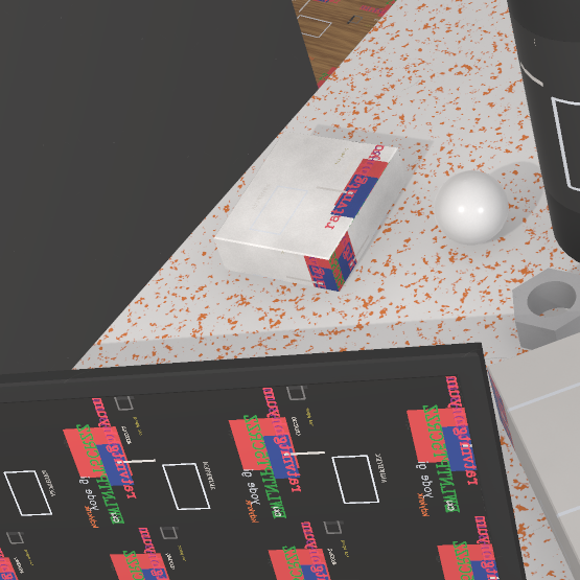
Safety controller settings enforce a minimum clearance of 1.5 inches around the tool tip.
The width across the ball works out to 1.5 inches.
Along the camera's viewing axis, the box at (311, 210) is 41.8 inches out.
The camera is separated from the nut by 39 inches.
